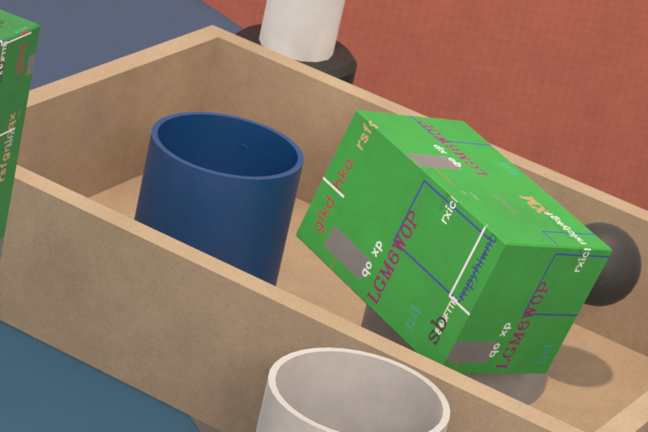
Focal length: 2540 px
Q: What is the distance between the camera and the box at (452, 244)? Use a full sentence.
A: The distance between the lens and the box at (452, 244) is 115 cm.
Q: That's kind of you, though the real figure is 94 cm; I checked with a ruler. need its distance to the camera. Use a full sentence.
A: Along the camera's viewing axis, the box at (452, 244) is 94 cm out.
